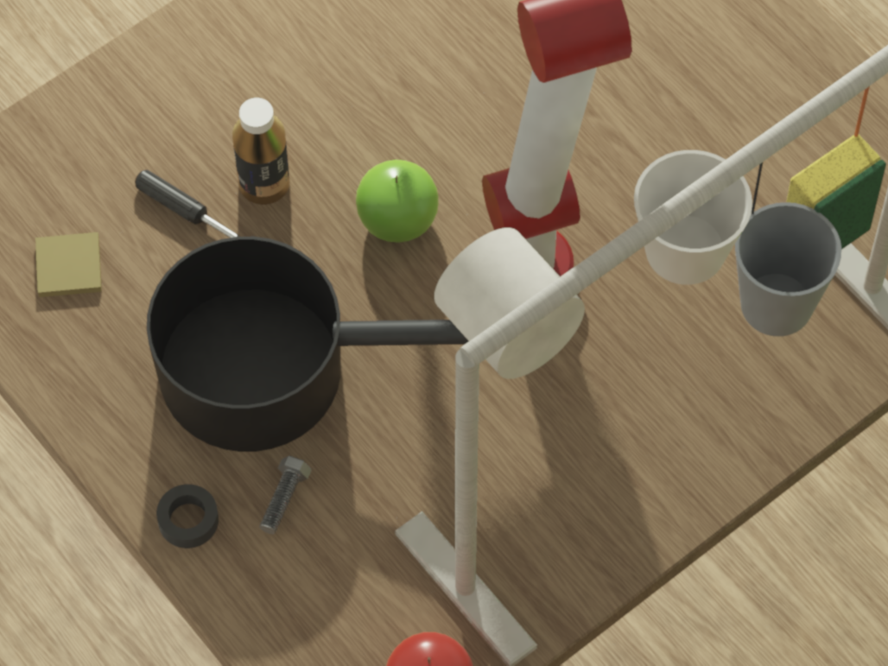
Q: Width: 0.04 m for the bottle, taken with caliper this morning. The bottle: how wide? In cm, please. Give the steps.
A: True size = 4.0 cm (as stated)
Answer: 4.0 cm
